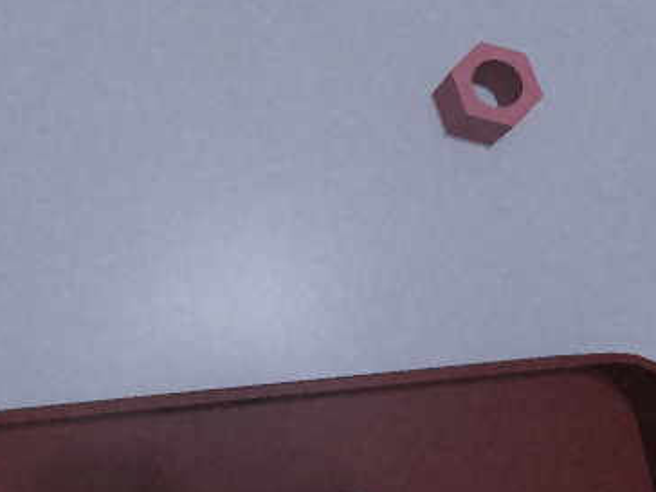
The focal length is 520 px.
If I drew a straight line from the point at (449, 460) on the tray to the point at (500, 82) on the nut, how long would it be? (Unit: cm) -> The Euclidean distance from the point at (449, 460) on the tray to the point at (500, 82) on the nut measures 17.9cm.
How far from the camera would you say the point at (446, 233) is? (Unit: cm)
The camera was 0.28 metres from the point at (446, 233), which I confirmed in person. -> The z-distance from the camera to the point at (446, 233) is 28cm.
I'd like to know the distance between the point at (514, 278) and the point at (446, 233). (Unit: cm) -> From the point at (514, 278) to the point at (446, 233) it is 4.1cm.
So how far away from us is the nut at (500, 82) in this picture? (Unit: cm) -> The nut at (500, 82) sits 29.8cm from the camera.
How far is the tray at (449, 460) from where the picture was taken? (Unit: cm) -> The tray at (449, 460) sits 24.9cm from the camera.
